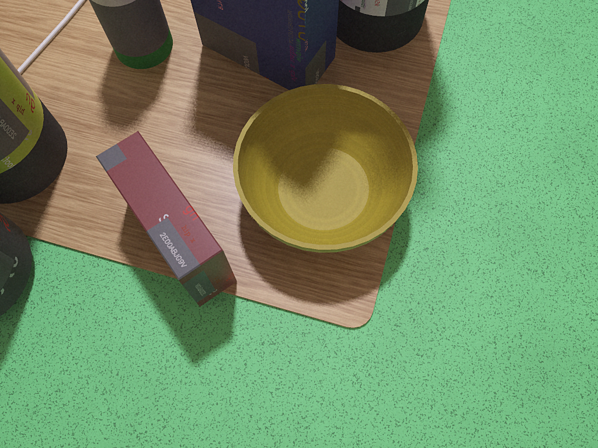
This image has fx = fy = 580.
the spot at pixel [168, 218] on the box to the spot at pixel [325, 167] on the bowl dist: 12.5 cm.
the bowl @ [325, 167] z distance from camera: 39.8 cm.
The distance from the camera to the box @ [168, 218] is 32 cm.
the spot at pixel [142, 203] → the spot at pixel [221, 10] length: 15 cm.
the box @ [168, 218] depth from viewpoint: 32 cm.
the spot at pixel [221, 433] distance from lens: 34.4 cm.
